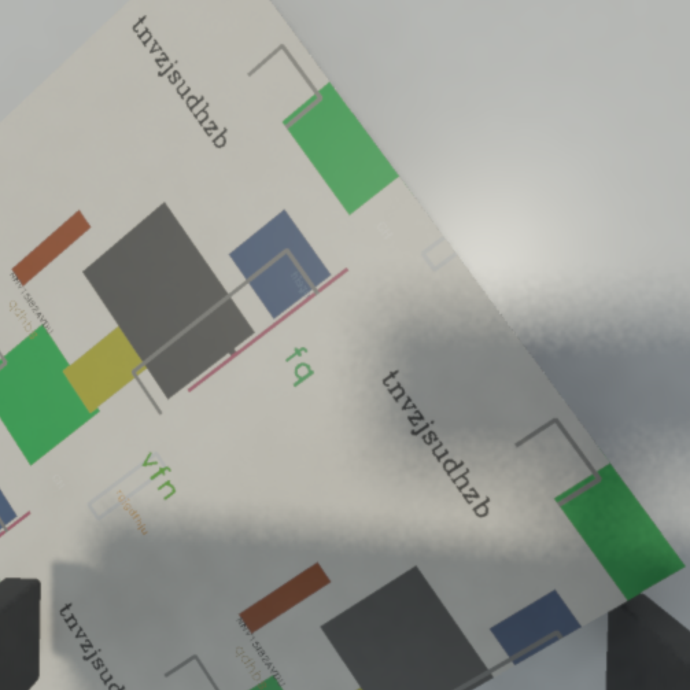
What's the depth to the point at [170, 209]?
14 cm
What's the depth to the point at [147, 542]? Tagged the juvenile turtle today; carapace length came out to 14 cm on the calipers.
14.3 cm
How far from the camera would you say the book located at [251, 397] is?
13.8 cm
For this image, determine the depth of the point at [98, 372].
14.5 cm
